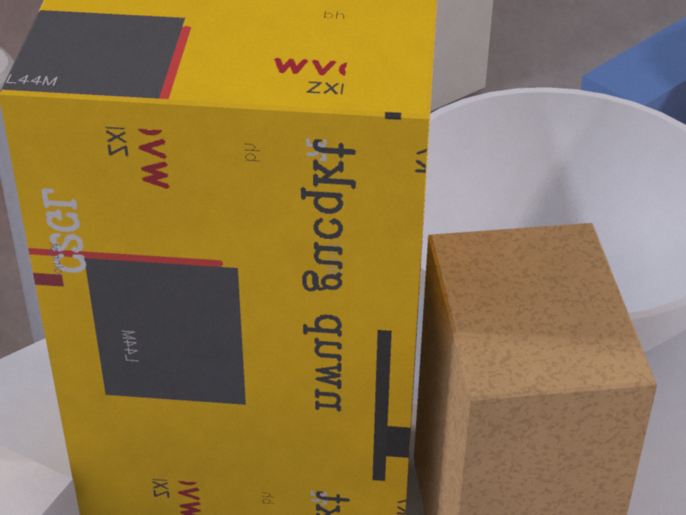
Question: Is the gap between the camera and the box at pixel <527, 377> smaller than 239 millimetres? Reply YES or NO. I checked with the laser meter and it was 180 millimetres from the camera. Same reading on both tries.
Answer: YES

